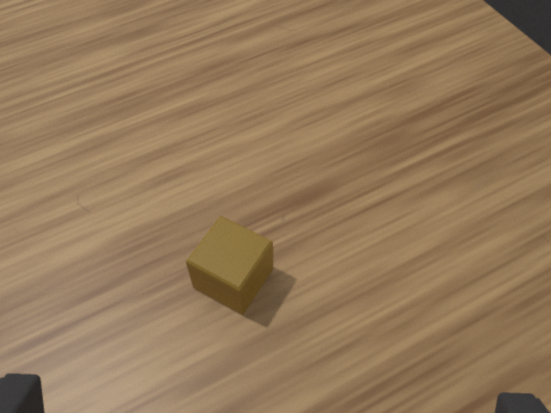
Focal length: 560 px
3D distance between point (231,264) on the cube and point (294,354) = 40mm
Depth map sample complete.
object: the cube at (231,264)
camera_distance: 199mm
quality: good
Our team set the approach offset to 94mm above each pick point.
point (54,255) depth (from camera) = 227mm
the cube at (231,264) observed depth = 199mm
